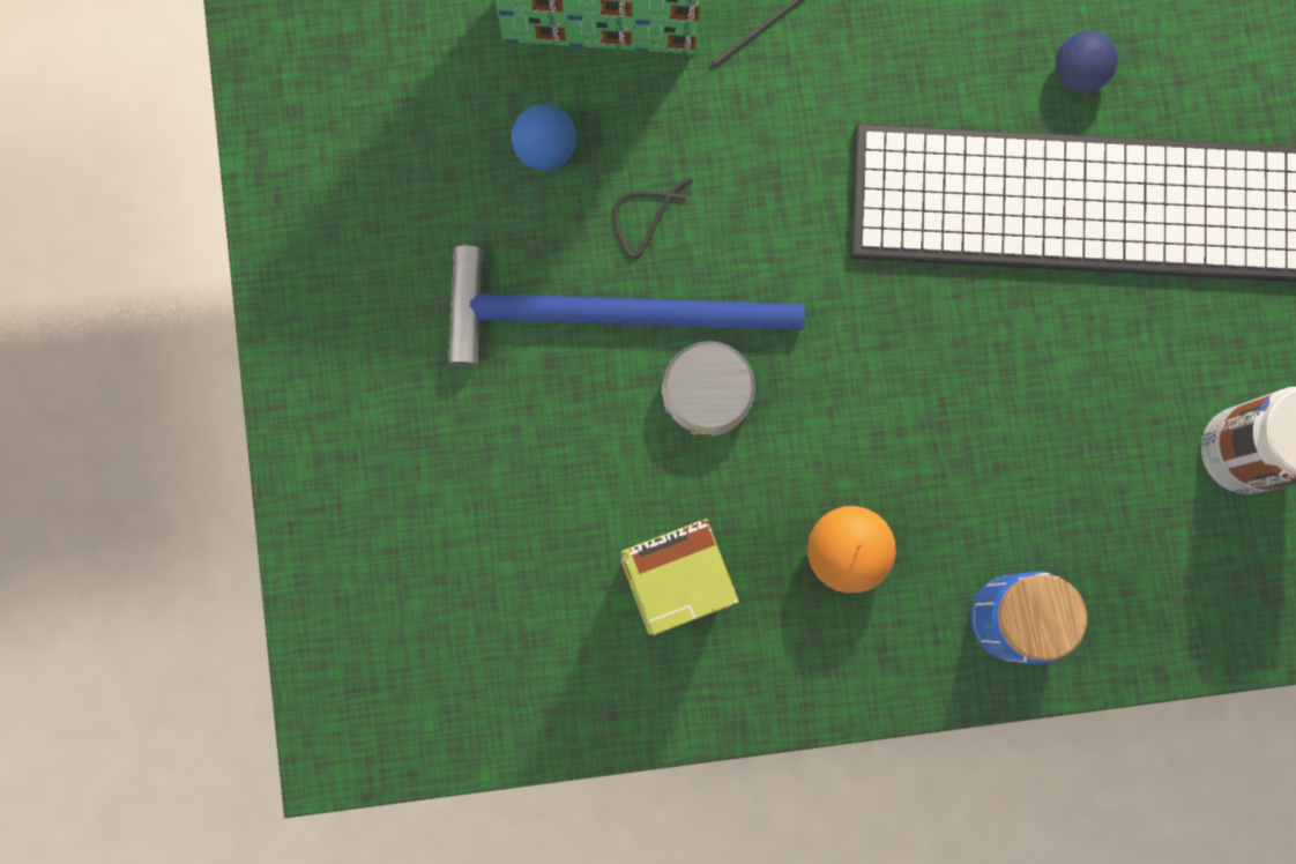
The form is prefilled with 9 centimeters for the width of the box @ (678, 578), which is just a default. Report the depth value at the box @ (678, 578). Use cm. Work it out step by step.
Real span ≈ 7.4 cm
Opposite edges: (633, 594), (722, 560)
Span in the image = √((722 − 633)² + (594 − 560)²) = 95 px
Focal length ≈ 1390 px
Depth = focal length × real span ÷ span in the image = 1390 × 7.4 ÷ 95 = 108.3 cm
